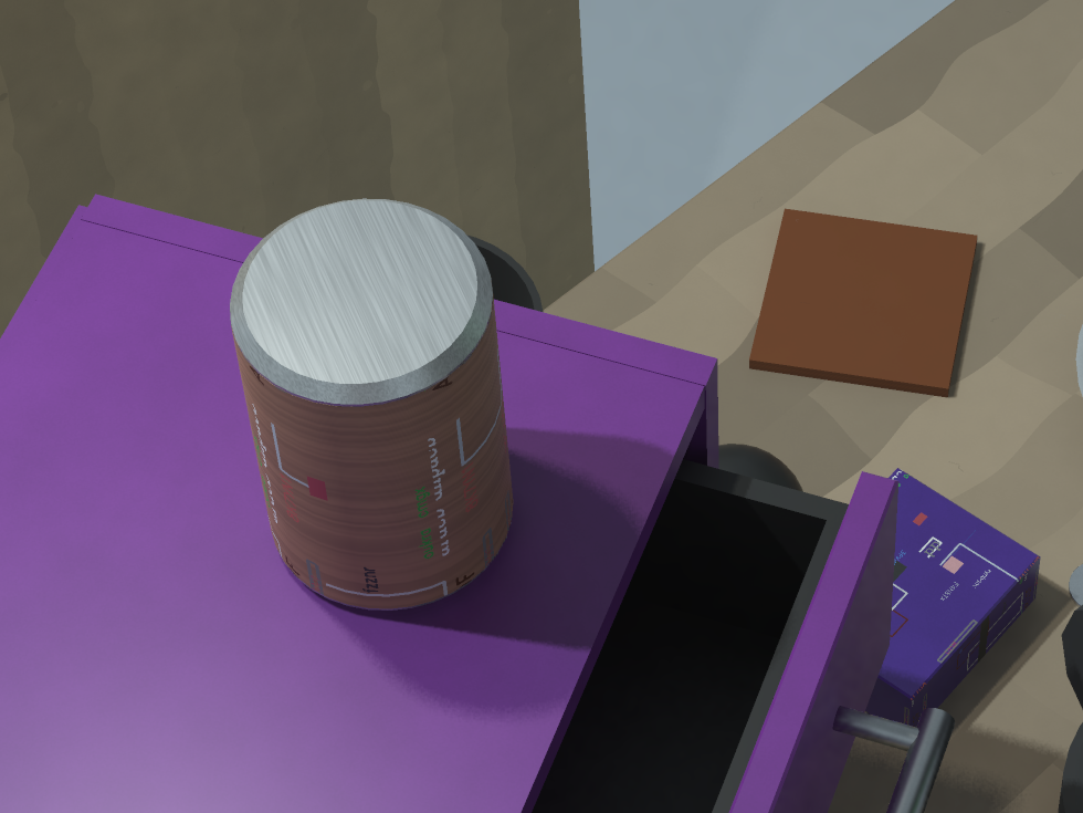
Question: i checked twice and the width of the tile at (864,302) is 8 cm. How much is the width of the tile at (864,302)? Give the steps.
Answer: True size ≈ 8.0 cm, as given
There's nothing to calculate: the width is 8.0 cm.
